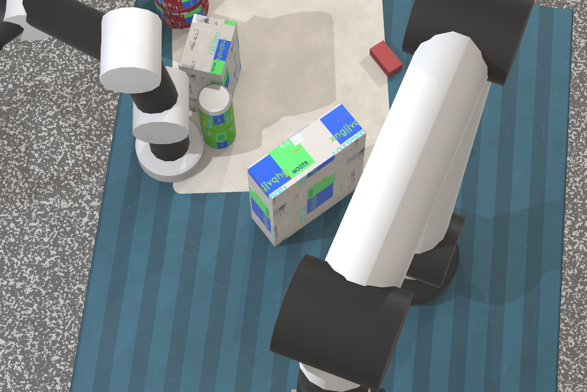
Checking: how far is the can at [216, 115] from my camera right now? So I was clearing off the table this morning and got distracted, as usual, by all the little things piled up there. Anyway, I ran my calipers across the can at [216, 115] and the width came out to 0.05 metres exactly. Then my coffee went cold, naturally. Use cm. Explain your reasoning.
Physical span = 5.0 cm (from the question)
Edge pixels: (199, 118), (233, 113)
Span in the image = sqrt((233 - 199)**2 + (118 - 113)**2) = 34 px
Focal length ~ 1420 px
Depth = focal length * physical span / span in the image = 1420 * 5.0 / 34 = 208.8 cm
